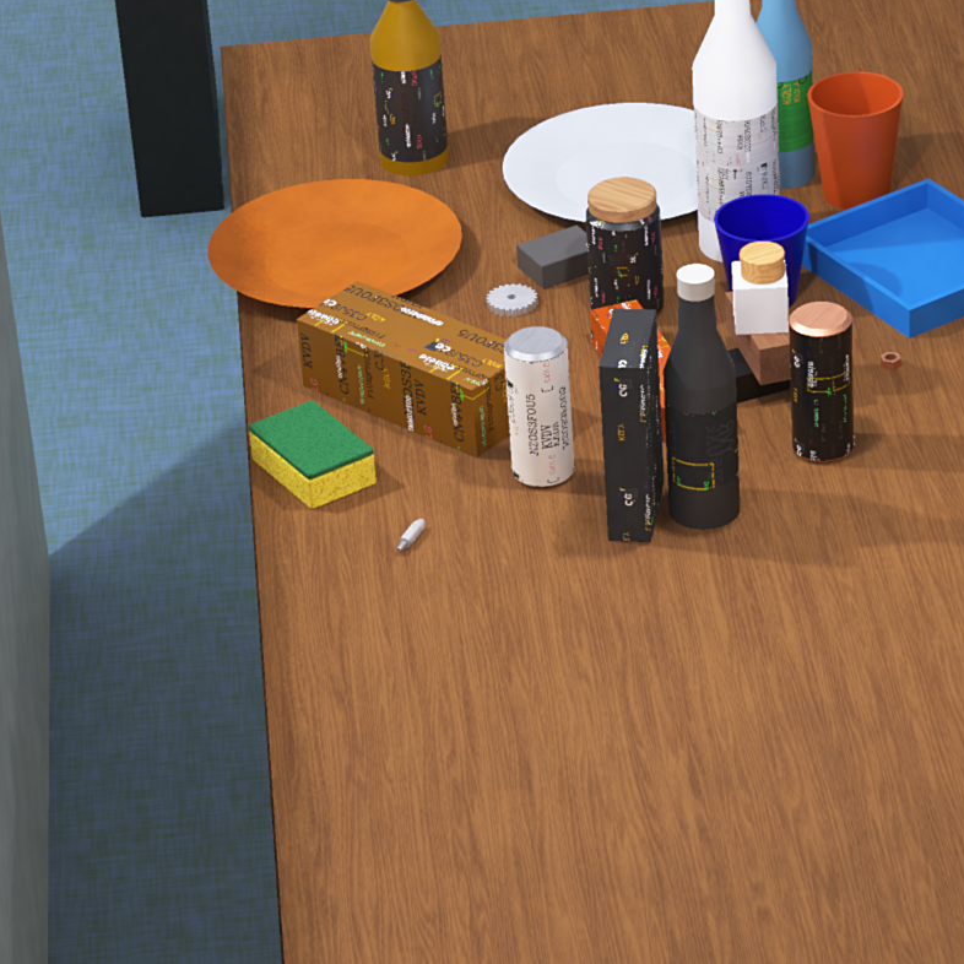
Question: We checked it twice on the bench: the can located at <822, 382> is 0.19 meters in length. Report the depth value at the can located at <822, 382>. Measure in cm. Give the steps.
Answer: Actual span ≈ 19.0 cm, as given
Endpoints: (820, 302), (823, 462)
Span in pixels = √((823 - 820)² + (462 - 302)²) = 160 px
Focal length ≈ 4200 px
Distance = focal length × actual span / span in pixels = 4200 × 19.0 / 160 = 498.8 cm
